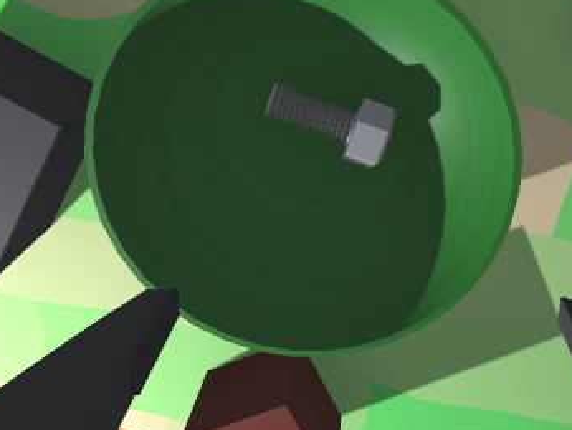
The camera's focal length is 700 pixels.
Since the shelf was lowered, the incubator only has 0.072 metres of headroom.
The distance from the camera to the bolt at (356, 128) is 0.282 metres.
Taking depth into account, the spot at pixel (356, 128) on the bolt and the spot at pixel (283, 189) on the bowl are 0.057 metres apart.
